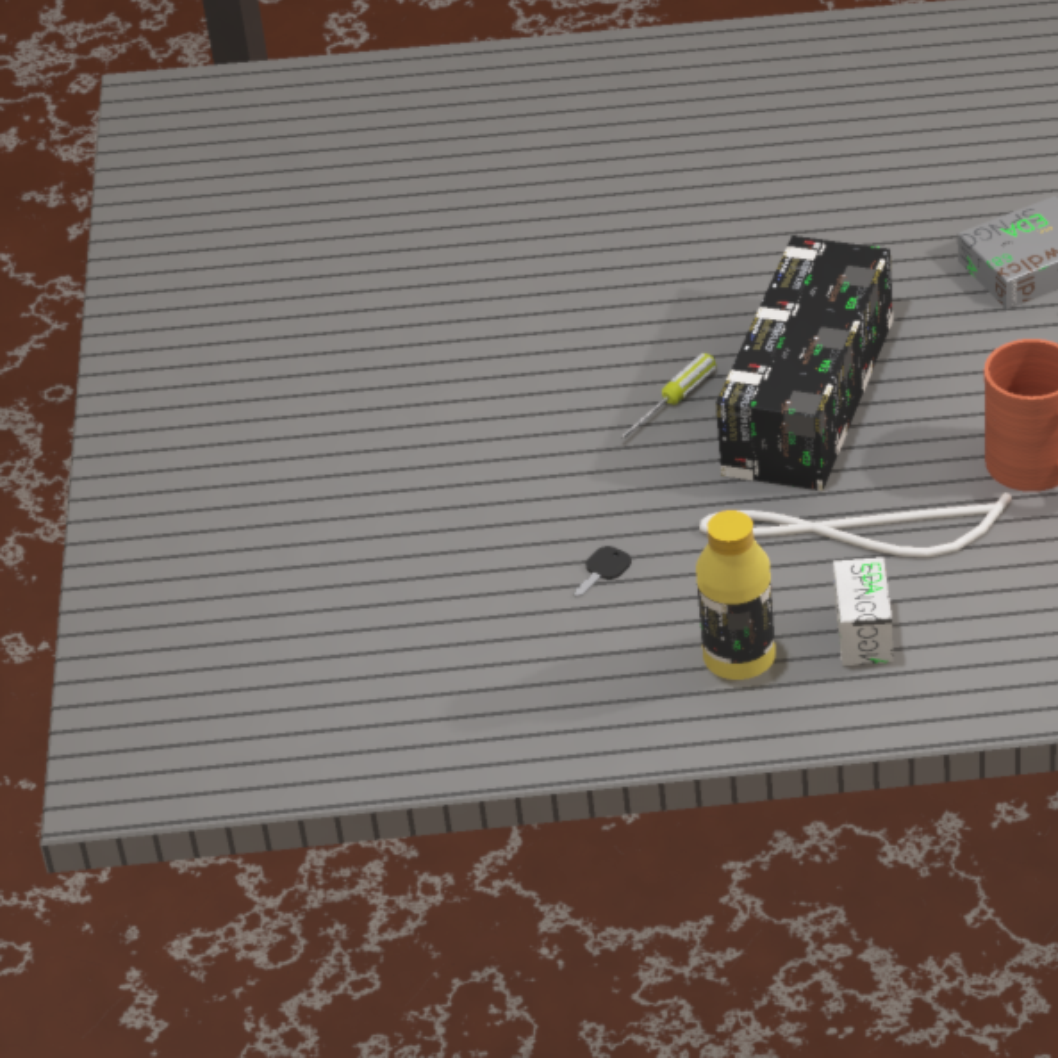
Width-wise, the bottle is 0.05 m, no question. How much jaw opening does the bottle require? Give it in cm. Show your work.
True size ≈ 5.0 cm, as given
So the width is 5.0 cm.
